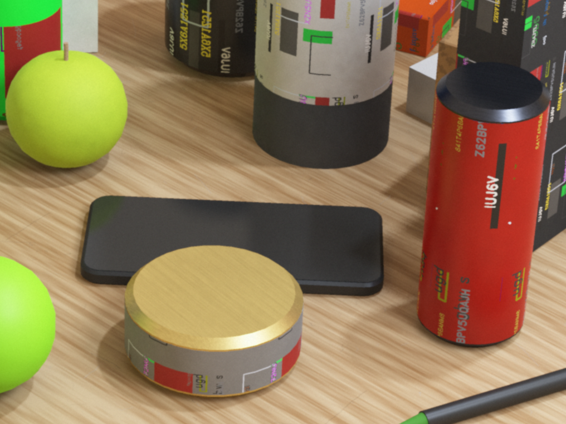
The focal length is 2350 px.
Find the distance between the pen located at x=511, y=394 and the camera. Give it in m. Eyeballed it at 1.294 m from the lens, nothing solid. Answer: 1.098 m
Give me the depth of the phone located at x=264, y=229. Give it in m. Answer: 1.209 m
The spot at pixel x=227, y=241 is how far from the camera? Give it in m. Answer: 1.198 m
